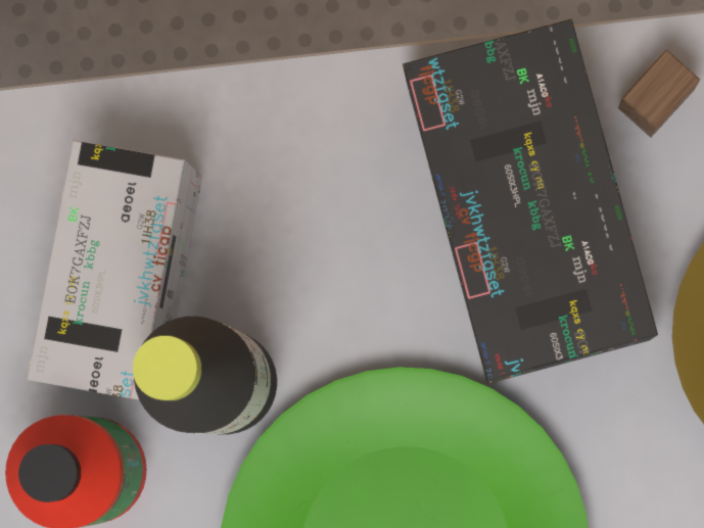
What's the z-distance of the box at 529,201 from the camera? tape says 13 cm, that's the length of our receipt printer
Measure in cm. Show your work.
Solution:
Real span ≈ 18.2 cm
Endpoints: (487, 41), (573, 360)
Span in pixels = sqrt((573 - 487)^2 + (360 - 41)^2) = 330 px
Focal length ≈ 2140 px
Distance from the camera = focal length * real span / span in pixels = 2140 * 18.2 / 330 = 118.0 cm
